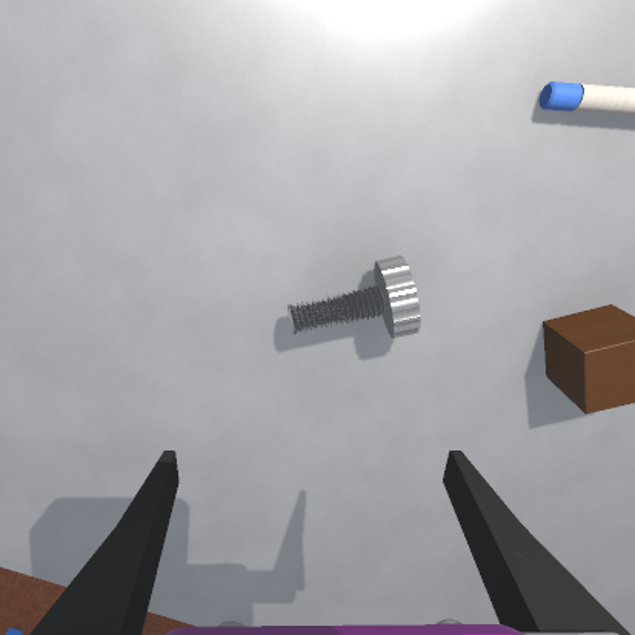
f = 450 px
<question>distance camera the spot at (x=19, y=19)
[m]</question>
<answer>0.175 m</answer>
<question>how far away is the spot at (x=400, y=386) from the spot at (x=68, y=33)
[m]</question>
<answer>0.236 m</answer>
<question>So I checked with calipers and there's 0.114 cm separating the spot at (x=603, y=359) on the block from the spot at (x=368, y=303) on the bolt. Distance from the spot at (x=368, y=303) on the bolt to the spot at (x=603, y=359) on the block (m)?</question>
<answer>About 0.114 m, going by the photo. Is 0.114 cm a typo?</answer>
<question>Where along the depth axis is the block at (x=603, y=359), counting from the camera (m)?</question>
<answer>0.222 m</answer>
